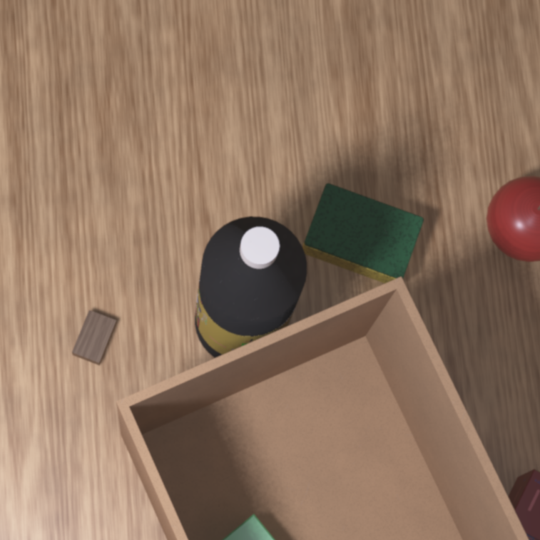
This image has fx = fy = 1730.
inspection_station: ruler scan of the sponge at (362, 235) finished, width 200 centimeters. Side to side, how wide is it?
That 200 centimeters doesn't fit this picture. I'd estimate 10 centimeters.

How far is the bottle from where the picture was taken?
About 139 centimeters

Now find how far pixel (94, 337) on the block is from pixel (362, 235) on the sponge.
About 27 centimeters

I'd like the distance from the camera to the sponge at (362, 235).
About 164 centimeters

